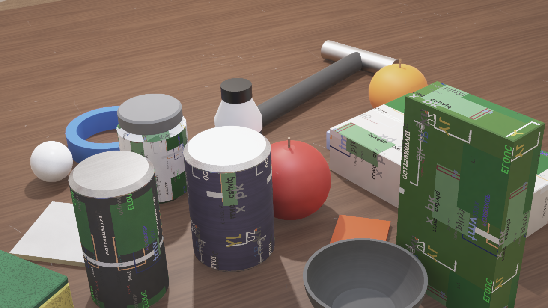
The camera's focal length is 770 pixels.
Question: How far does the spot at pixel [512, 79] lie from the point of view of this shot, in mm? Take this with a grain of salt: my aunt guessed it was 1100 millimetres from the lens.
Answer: 989

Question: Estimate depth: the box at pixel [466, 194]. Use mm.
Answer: 565

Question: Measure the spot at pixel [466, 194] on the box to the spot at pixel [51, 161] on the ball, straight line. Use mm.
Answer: 429

